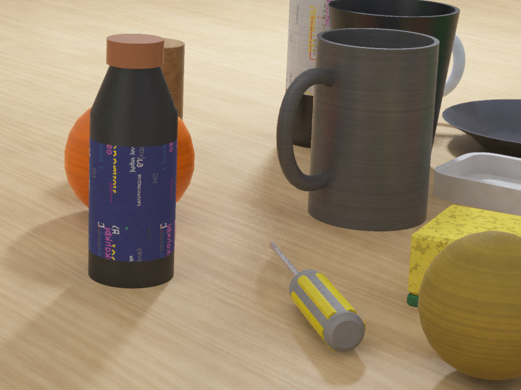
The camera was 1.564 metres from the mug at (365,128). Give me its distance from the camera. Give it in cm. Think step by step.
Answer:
Depth = 156.4 cm, as given
No estimate is needed, so the answer is 156.4 cm.
